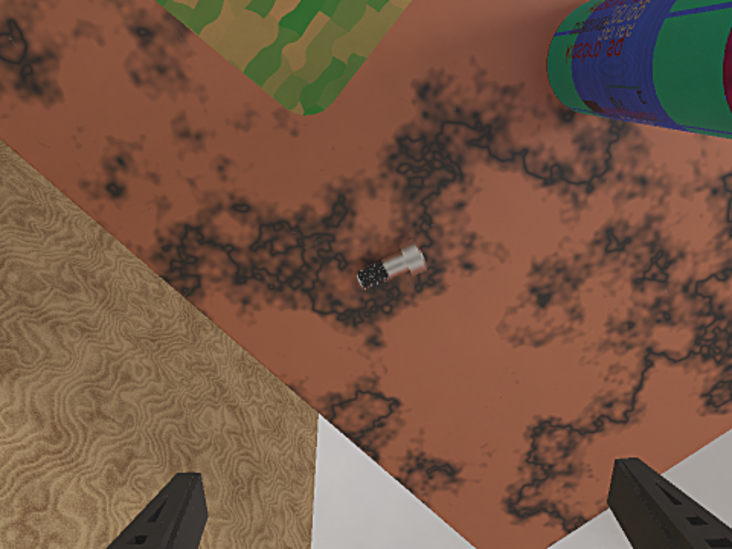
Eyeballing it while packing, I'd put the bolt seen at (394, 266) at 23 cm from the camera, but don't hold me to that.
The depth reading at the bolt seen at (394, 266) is 28 cm.
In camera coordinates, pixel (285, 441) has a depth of 70 cm.
